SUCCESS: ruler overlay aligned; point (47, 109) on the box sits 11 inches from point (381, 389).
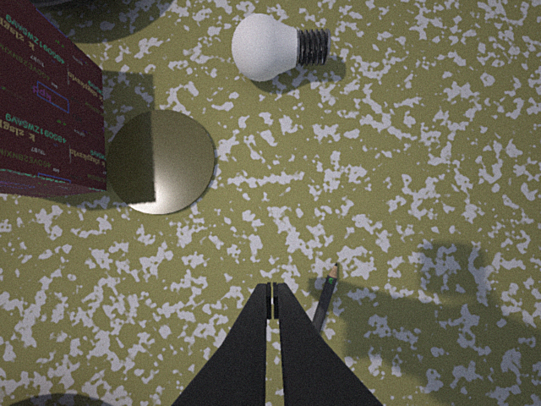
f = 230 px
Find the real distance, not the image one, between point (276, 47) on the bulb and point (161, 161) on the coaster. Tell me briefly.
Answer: Straight line: 4.5 inches.
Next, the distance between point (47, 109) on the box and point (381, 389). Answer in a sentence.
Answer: The stated value is 11 inches.
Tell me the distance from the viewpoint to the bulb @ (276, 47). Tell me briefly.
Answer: 6 inches.
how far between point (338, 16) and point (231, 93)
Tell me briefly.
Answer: Straight line: 4.4 inches.
